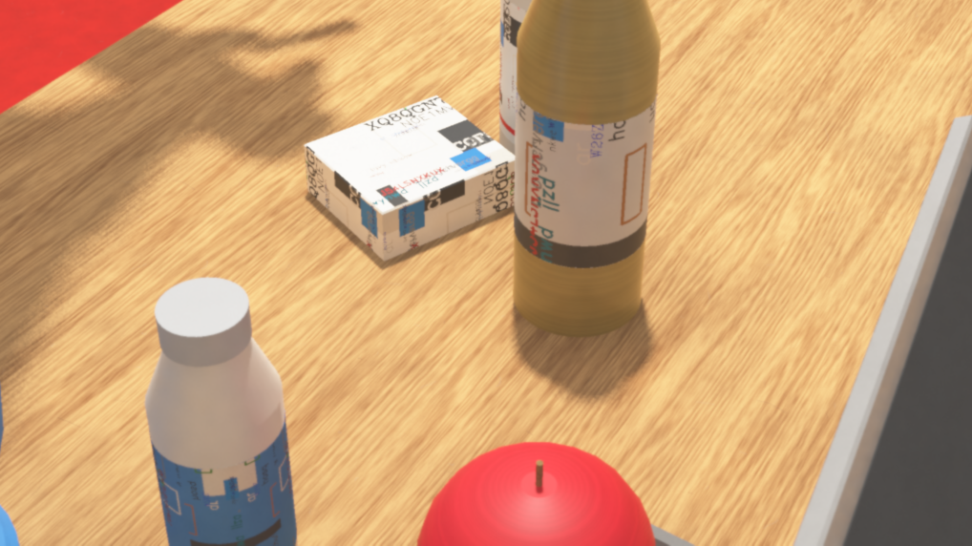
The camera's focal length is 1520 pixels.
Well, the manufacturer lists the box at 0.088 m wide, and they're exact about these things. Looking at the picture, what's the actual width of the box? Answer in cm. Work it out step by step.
Real size ≈ 8.8 cm (from the question)
There's nothing to calculate: the width is 8.8 cm.
